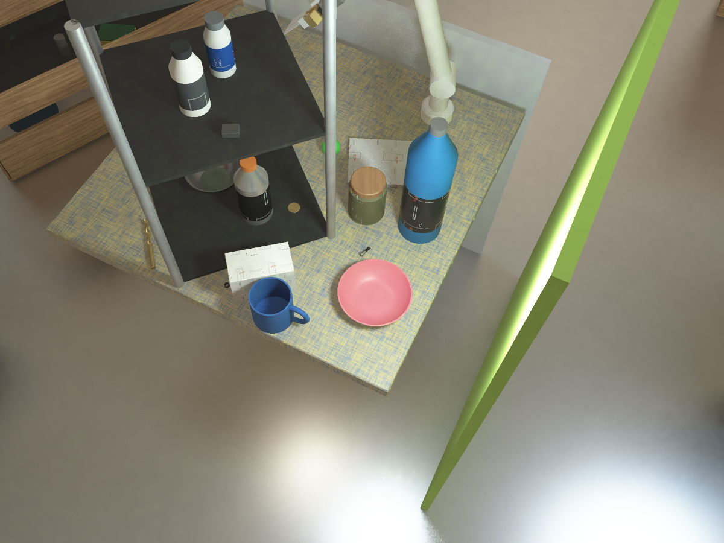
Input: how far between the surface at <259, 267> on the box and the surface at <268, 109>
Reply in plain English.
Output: I'd say 29 centimeters.
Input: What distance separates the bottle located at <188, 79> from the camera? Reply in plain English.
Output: The depth is 107 centimeters.
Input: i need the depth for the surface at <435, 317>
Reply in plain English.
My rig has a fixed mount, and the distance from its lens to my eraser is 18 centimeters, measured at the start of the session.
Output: Looks like 210 centimeters.
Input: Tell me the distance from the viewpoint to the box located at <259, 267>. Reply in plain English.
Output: About 129 centimeters from the camera.
